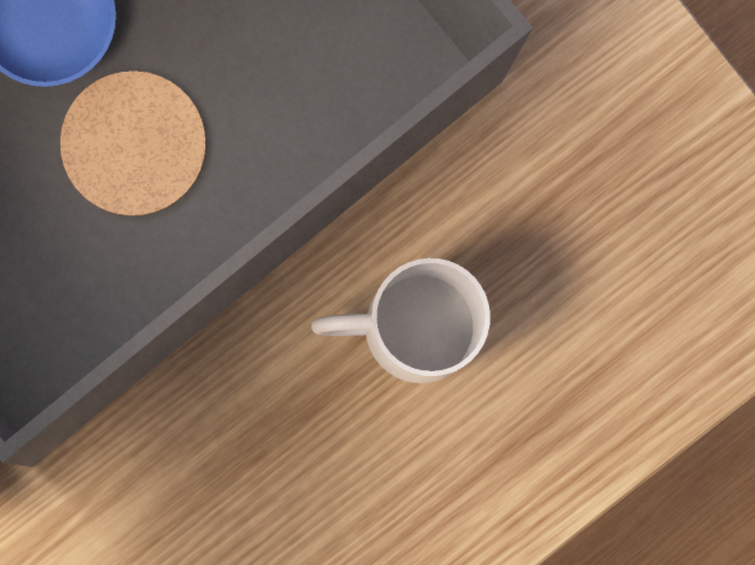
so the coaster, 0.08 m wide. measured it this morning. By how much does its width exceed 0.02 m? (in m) 0.06 m.
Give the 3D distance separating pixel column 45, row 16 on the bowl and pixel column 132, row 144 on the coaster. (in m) About 0.09 m.
